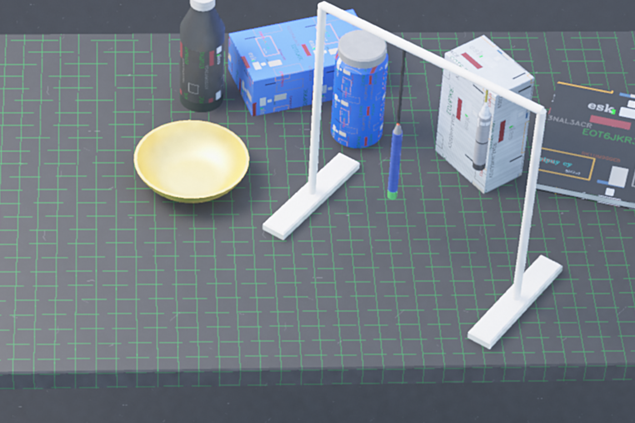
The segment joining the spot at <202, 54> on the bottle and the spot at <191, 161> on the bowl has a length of 0.13 metres.
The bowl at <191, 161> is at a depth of 3.18 metres.
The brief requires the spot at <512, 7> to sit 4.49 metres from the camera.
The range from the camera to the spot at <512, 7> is 4.56 metres.
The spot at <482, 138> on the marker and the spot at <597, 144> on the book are 0.37 metres apart.
